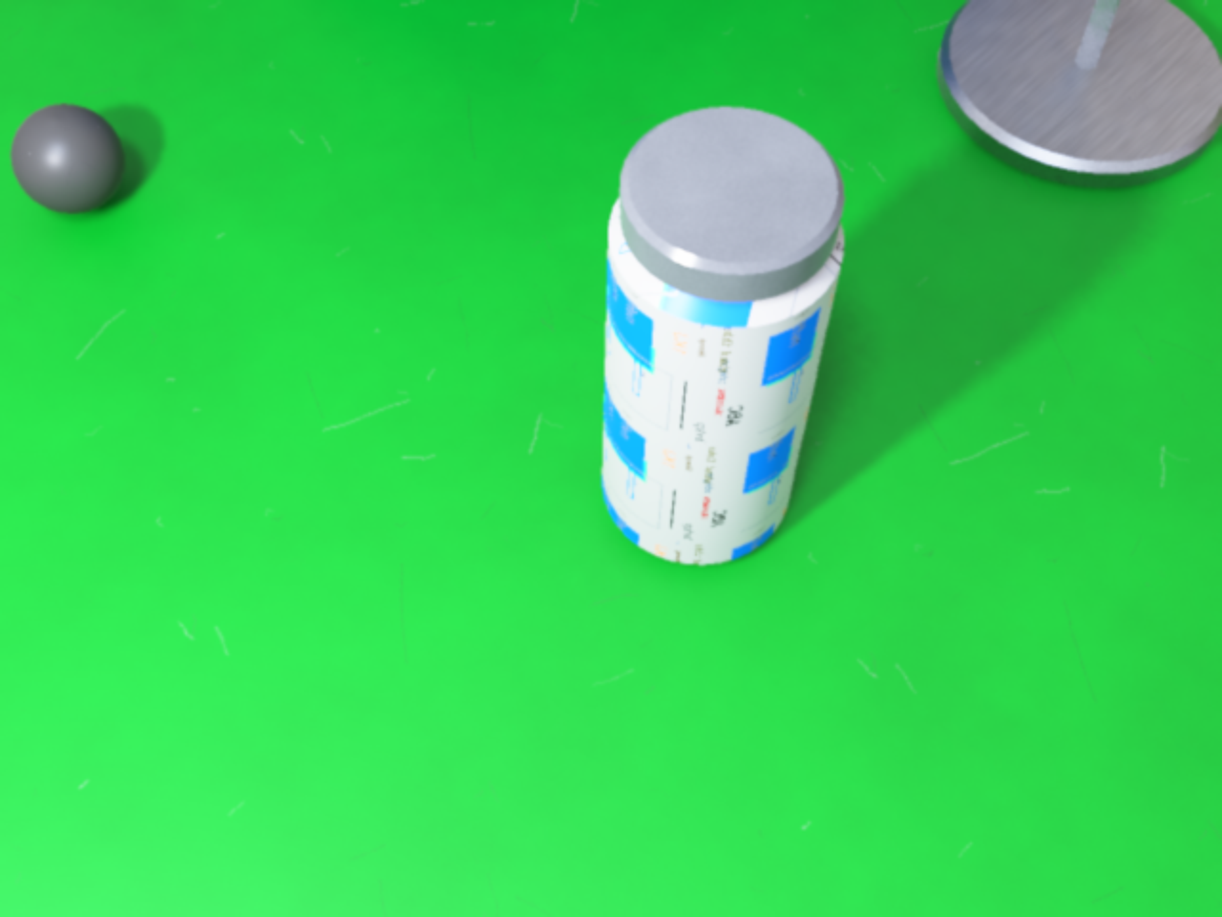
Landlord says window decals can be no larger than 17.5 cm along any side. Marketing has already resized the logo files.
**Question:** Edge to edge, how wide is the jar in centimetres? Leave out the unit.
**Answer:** 5.9

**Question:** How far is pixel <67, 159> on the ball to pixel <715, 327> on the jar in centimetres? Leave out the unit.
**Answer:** 28

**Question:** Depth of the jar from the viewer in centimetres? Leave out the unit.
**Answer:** 39.1

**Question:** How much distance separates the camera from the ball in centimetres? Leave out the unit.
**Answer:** 54.7

